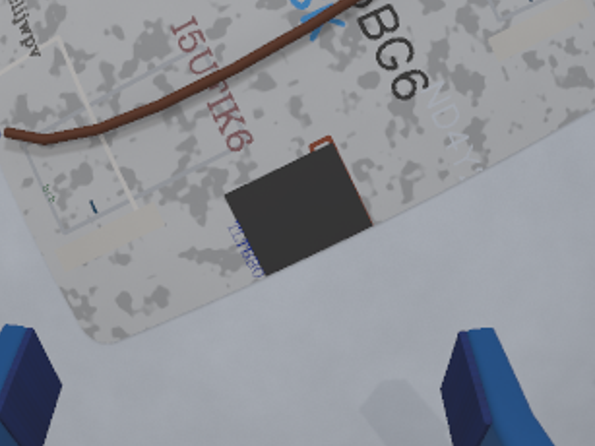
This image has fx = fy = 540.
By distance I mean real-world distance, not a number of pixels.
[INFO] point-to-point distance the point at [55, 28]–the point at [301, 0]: 9.7 cm
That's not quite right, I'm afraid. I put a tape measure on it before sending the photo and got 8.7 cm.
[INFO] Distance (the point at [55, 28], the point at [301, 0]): 8.7 cm
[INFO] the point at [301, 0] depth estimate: 16.5 cm
